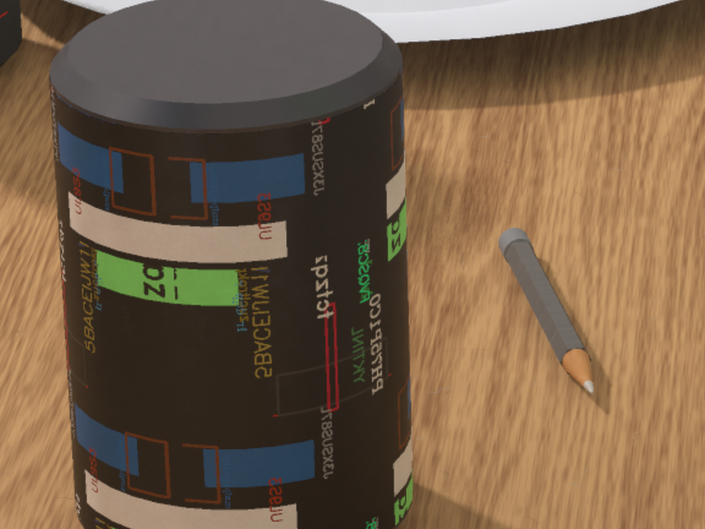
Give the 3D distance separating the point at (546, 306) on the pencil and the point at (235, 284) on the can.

About 15.9 cm.

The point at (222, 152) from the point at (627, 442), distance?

About 14.9 cm.

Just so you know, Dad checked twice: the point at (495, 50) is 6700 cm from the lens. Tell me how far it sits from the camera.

6700 cm can't be right. It looks like about 118.1 cm.

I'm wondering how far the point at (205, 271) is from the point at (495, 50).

About 33.4 cm.

